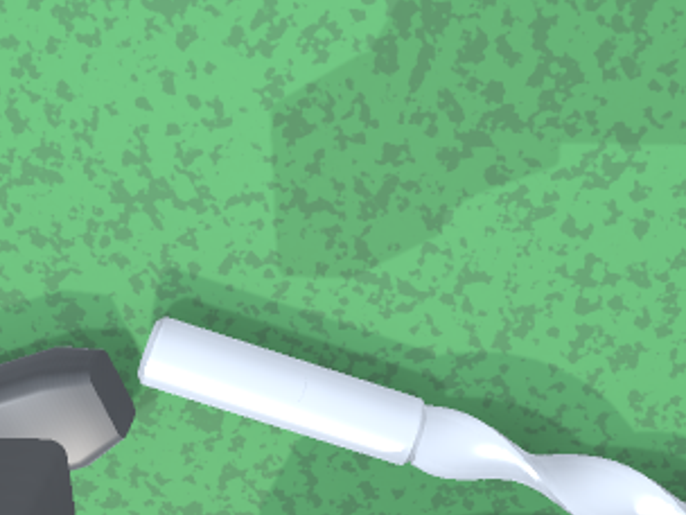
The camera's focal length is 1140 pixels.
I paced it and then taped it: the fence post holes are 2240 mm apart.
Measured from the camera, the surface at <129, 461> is 165 mm away.
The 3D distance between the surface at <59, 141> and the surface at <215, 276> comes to 26 mm.
